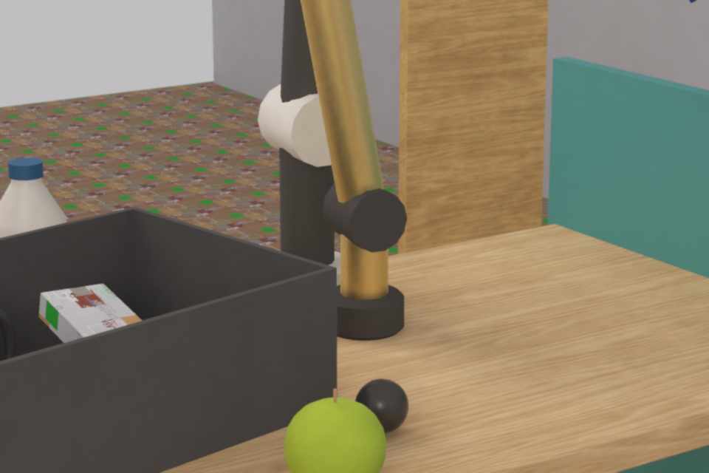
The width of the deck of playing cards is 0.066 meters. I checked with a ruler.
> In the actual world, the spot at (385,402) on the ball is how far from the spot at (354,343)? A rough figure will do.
0.2 meters.
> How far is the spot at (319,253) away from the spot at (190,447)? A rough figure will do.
0.4 meters.
